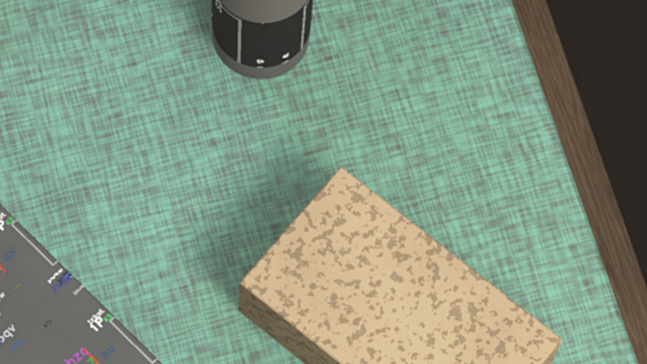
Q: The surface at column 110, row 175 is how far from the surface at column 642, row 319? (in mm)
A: 836
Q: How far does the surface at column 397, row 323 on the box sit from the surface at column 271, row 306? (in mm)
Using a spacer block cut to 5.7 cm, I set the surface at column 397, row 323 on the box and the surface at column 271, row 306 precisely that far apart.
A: 57
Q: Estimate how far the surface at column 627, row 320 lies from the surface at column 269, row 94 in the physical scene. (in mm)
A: 793
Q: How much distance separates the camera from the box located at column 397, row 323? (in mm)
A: 1197
